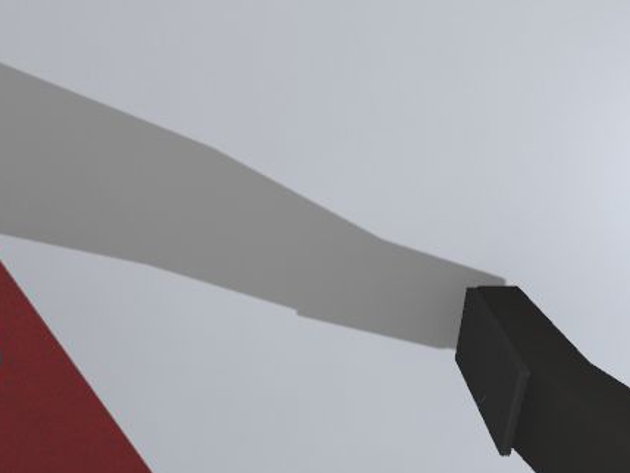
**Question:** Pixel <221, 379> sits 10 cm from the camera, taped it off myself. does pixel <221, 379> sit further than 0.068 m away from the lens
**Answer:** yes

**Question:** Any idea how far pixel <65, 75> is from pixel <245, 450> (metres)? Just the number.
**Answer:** 0.08

